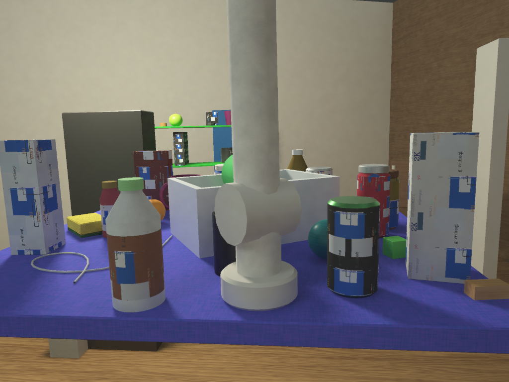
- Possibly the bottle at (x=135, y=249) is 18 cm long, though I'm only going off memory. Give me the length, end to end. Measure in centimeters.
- I'd say 16.2 cm.
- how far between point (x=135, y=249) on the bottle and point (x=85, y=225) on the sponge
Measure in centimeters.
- I get 41.8 cm.
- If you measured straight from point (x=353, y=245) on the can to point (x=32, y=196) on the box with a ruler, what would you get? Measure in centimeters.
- Somewhere around 56.4 cm.
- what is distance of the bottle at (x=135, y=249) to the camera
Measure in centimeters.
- It's roughly 45.1 cm from the lens.
